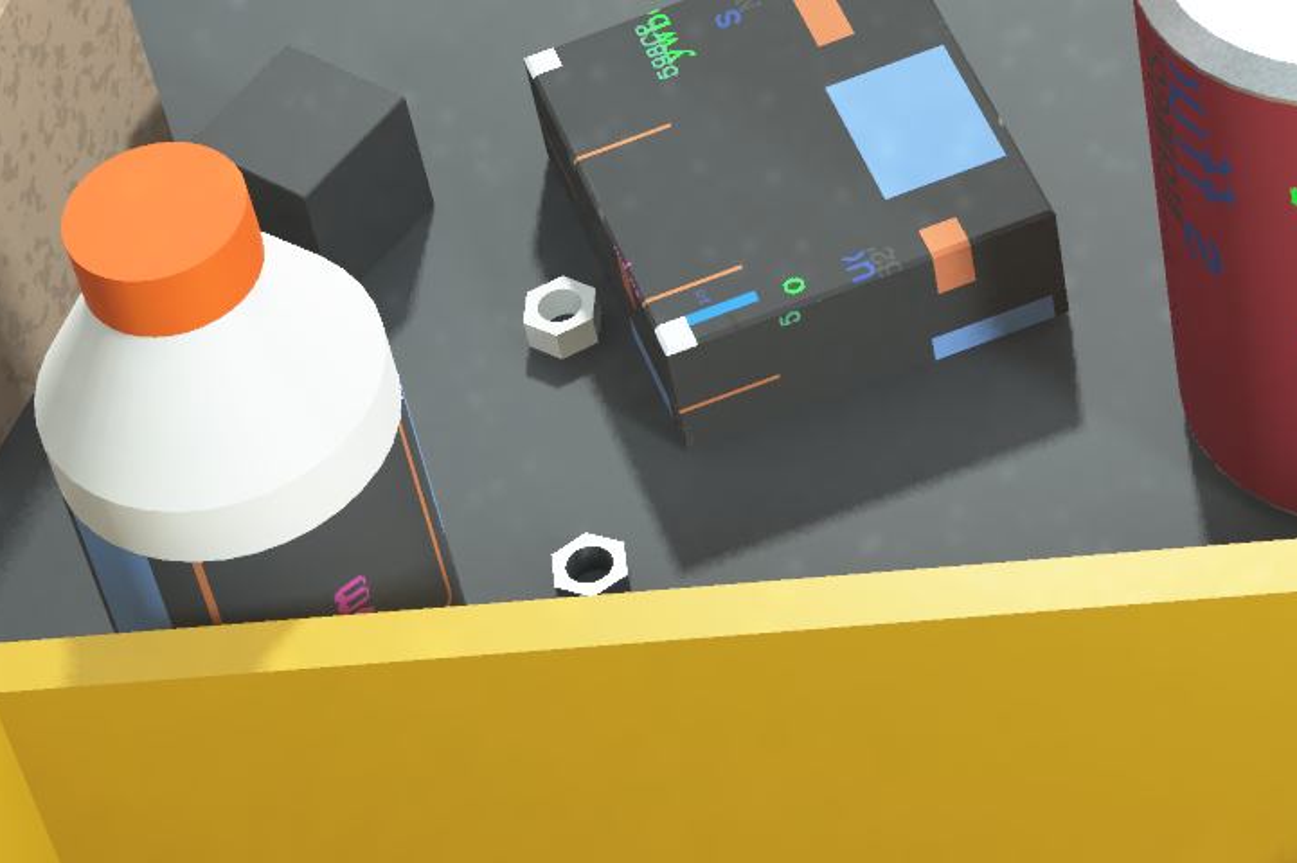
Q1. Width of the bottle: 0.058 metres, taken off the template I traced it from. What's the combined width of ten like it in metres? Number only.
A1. 0.58

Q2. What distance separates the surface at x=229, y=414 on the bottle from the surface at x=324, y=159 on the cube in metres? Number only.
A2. 0.144

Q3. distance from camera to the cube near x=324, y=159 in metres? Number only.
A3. 0.927

